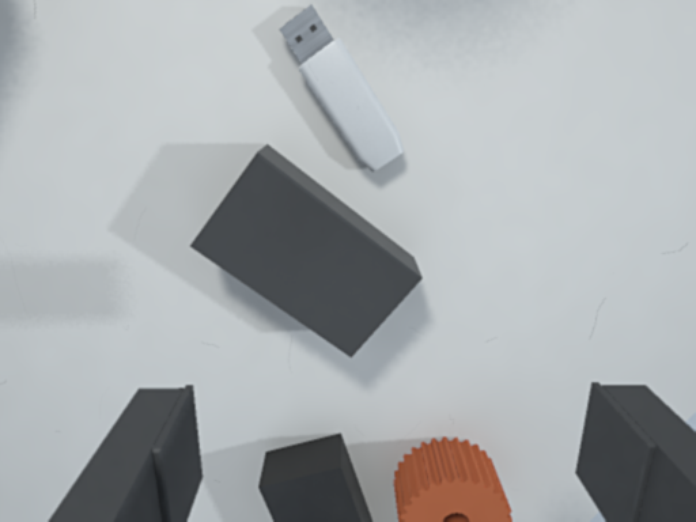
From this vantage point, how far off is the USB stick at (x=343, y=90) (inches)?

6 inches

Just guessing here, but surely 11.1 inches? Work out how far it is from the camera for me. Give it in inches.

6 inches

